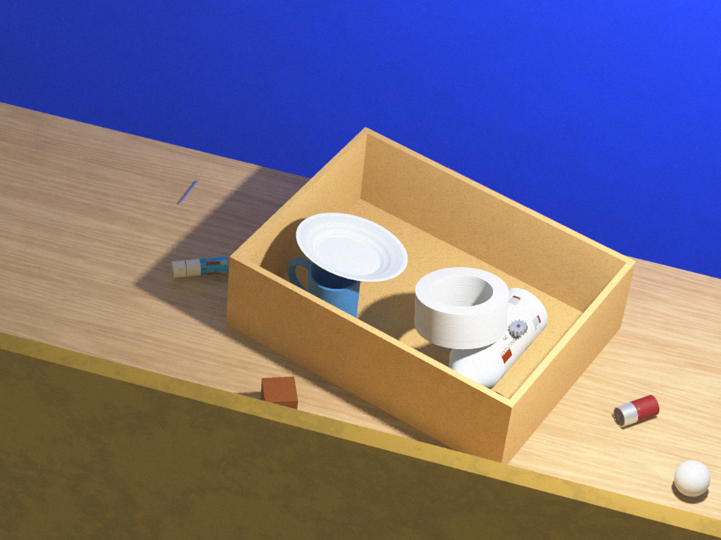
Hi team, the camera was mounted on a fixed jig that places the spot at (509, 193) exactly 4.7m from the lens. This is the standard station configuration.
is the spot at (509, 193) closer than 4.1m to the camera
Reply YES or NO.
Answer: NO
